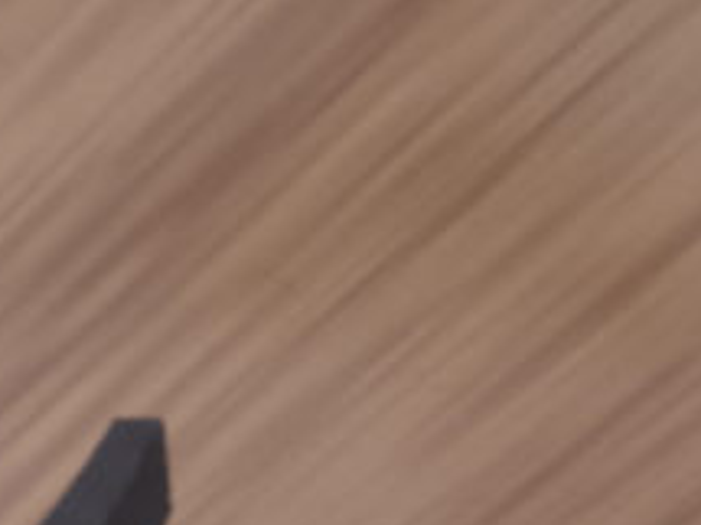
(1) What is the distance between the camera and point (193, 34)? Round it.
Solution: 16 cm
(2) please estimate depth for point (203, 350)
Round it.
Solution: 18 cm
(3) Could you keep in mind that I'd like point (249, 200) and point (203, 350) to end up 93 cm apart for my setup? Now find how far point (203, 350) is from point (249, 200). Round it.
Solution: 3 cm
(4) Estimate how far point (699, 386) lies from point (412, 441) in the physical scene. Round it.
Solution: 5 cm
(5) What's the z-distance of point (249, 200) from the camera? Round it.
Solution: 17 cm
